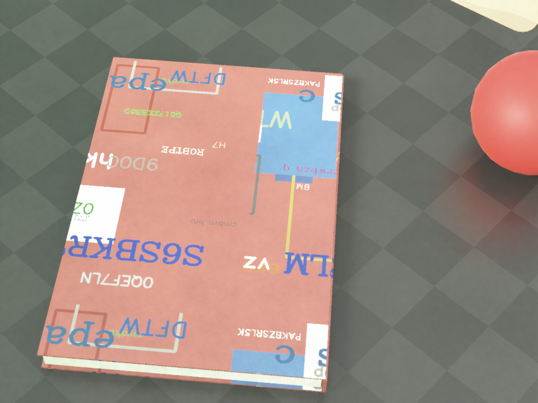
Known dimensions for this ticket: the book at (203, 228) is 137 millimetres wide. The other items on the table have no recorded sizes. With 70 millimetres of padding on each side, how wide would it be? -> 277 millimetres
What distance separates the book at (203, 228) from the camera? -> 518 millimetres
